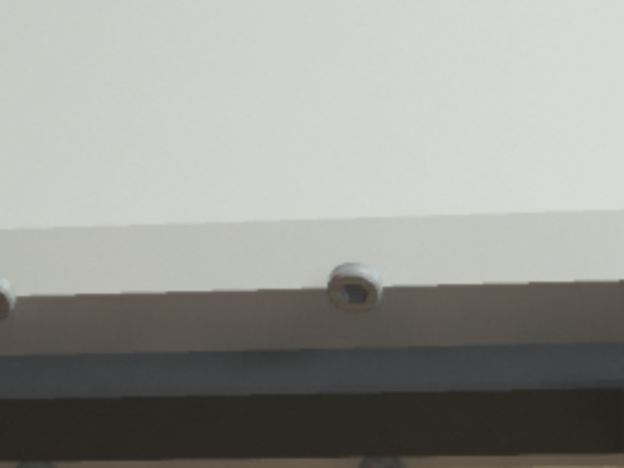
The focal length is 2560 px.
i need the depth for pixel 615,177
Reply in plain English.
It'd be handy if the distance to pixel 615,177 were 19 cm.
Depth: 23 cm.

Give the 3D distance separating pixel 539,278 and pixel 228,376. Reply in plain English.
About 3 cm apart.

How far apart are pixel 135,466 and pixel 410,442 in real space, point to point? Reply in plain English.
Straight line: 3 cm.

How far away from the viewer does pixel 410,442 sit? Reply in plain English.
It's about 23.3 cm away.

